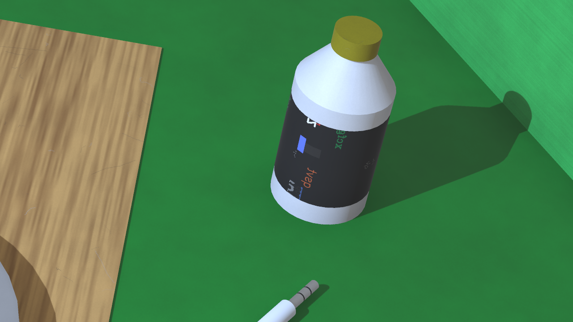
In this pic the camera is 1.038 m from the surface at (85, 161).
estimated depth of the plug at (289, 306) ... 0.958 m
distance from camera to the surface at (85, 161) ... 1.038 m
